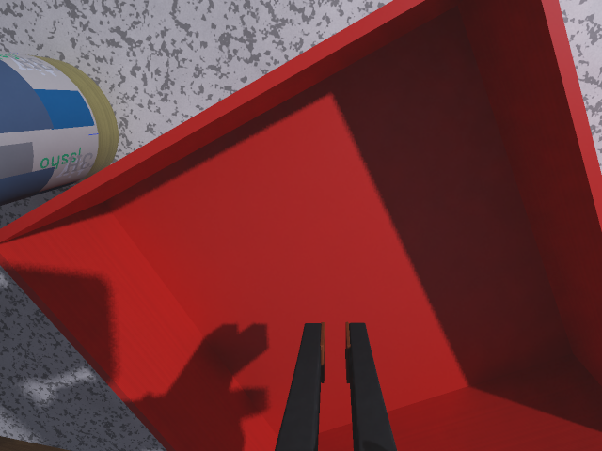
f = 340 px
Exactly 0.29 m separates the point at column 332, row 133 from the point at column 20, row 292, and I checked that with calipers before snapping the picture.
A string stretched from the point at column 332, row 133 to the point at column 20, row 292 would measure 0.29 m.
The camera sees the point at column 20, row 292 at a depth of 0.302 m.
